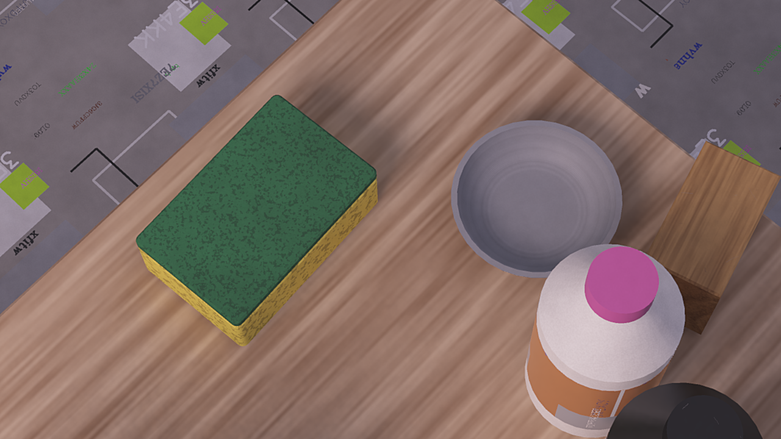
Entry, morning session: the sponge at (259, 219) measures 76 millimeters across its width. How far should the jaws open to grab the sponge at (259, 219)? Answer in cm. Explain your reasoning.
Actual size = 7.6 cm (given)
No estimate is needed, so the answer is 7.6 cm.
